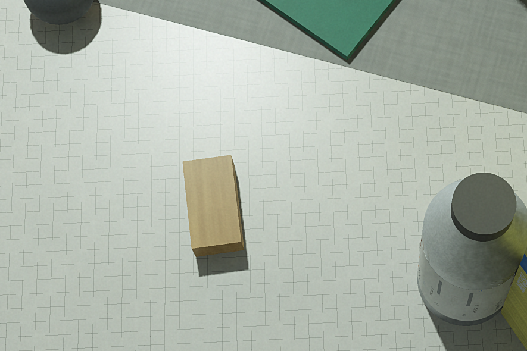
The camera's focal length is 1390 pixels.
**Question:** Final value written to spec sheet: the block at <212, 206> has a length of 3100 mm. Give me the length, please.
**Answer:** I think there's been a mix-up: it looks like 55 mm, not 3100 mm.

